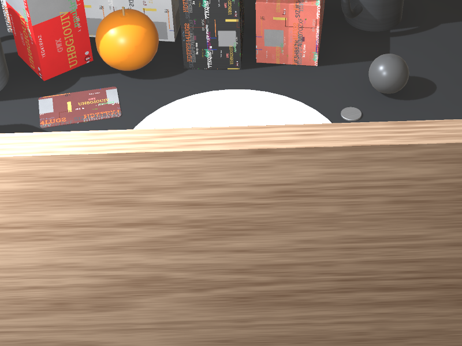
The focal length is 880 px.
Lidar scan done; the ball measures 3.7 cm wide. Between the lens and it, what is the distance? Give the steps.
Real size: about 3.7 cm (as stated)
Opposite edges: (374, 87), (403, 59)
Size in pixels = sqrt((403 - 374)^2 + (87 - 59)^2) = 40 px
Depth = focal length * real size / size in pixels = 880 * 3.7 / 40 = 81.4 cm
